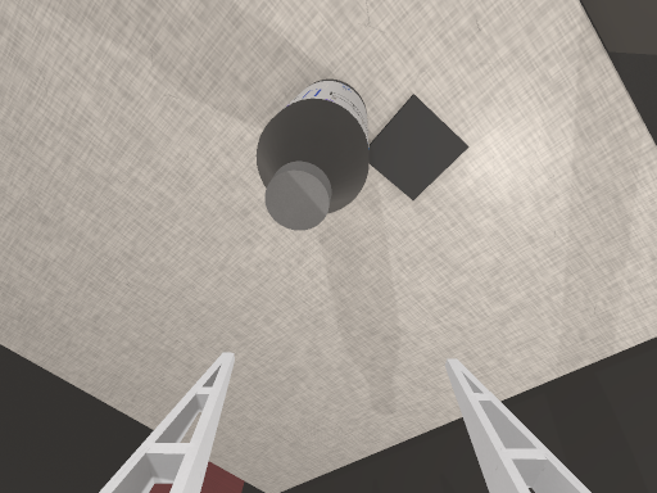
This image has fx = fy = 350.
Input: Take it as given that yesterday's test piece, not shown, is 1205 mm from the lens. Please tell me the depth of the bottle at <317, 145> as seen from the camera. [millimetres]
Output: 176 mm.
